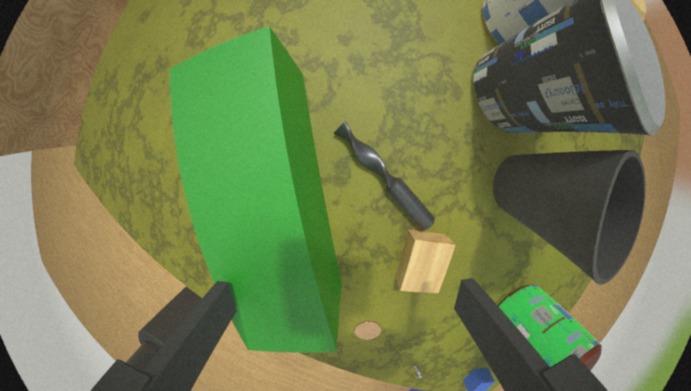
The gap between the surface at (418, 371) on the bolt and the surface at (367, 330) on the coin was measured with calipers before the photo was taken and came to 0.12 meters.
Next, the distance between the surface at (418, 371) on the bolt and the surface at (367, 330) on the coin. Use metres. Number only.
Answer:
0.12
